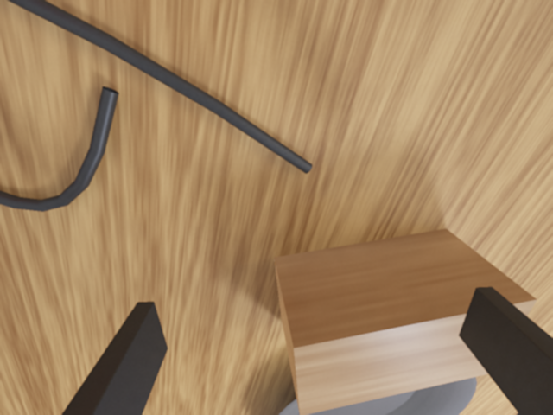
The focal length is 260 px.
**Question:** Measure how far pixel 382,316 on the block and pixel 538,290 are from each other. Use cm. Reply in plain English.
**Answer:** Somewhere around 16.3 cm.

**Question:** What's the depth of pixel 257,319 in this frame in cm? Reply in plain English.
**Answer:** Pixel 257,319 sits about 14.8 cm away.

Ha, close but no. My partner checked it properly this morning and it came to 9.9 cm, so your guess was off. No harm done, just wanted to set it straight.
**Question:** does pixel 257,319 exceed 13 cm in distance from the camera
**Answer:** no

